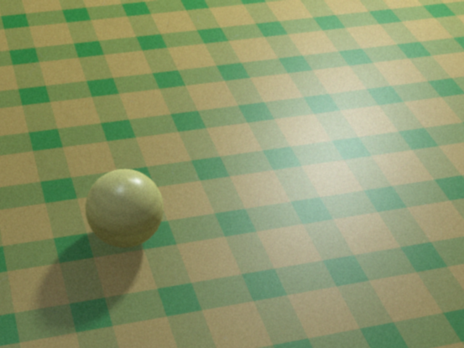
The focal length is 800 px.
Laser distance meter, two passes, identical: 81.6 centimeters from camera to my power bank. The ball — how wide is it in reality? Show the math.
Distance from the camera ≈ 39.6 cm
Opposite edges: (86, 208), (163, 208)
Span in the image = 163 - 86 = 77 px
Physical span = distance from the camera * span in the image / focal length = 39.6 * 77 / 800 = 3.8 cm
